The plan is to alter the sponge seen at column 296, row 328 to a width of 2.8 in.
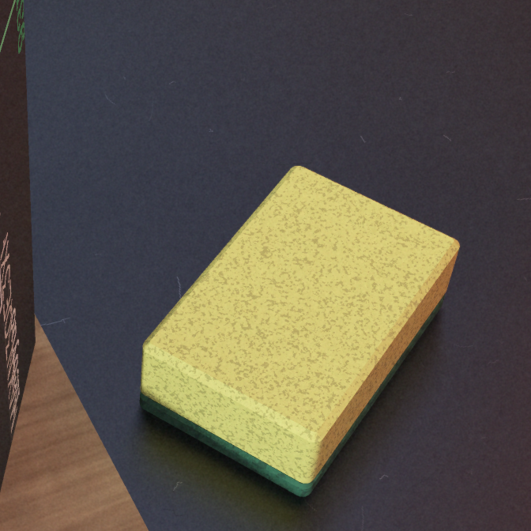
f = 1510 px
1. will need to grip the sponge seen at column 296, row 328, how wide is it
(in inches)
2.4 in
